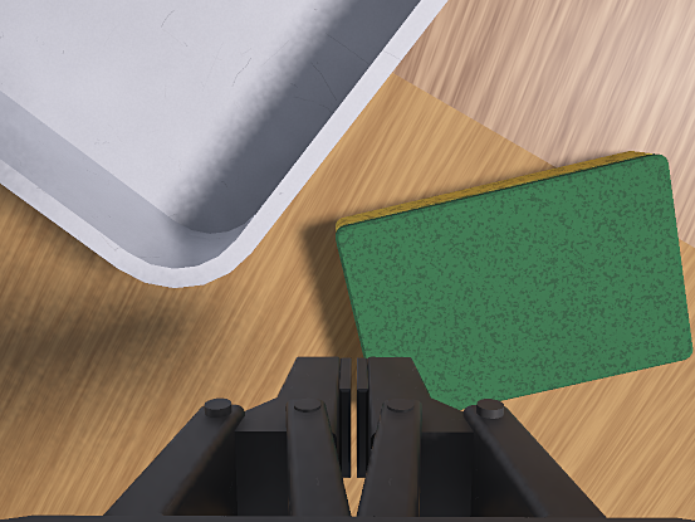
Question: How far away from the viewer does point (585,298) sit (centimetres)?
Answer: roughly 23.1 cm

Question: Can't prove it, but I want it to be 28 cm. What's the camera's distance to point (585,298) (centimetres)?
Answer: roughly 23.1 cm

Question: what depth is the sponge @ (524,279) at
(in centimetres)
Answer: roughly 22.9 cm

